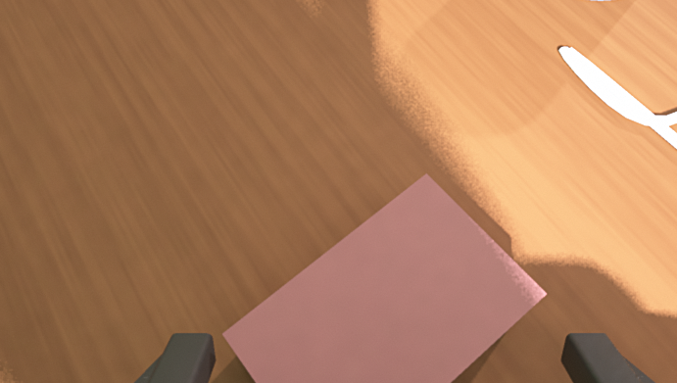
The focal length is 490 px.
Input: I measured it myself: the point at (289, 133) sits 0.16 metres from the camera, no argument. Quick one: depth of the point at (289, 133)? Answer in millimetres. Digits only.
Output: 160
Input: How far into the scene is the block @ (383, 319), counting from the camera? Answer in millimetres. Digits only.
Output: 112
